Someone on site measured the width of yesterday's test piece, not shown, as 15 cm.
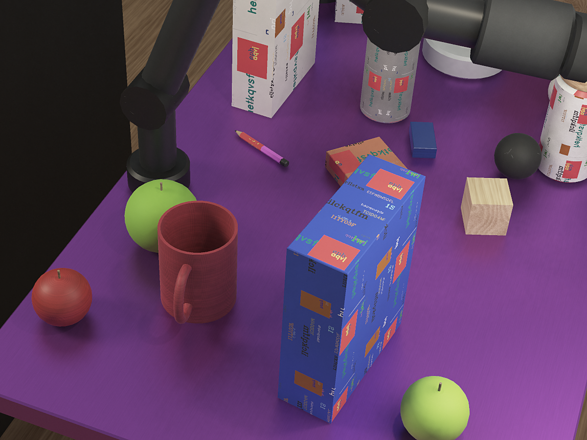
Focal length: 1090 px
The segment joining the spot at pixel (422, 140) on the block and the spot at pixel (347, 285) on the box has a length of 48 cm.
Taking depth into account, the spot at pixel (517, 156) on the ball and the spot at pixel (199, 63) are 162 cm apart.
